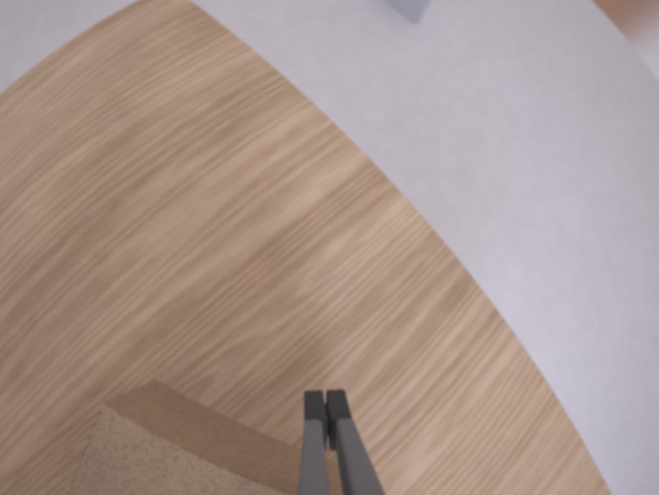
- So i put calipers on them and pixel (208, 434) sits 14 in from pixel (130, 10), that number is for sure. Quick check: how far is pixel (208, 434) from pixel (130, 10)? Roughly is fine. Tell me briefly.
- According to the information above, 14 in.
